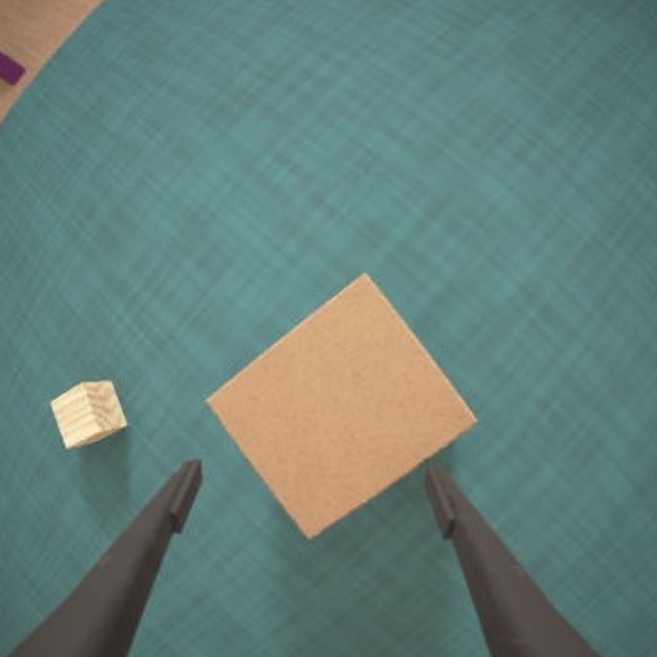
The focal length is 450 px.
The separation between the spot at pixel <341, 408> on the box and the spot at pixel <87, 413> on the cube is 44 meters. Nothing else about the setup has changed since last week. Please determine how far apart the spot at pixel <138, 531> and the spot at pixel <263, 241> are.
0.163 meters.
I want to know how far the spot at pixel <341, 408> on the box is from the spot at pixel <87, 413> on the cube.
Roughly 0.146 meters. The 44 meters figure must have the wrong number or unit.
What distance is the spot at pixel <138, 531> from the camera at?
0.089 meters.
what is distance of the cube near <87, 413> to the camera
0.205 meters.
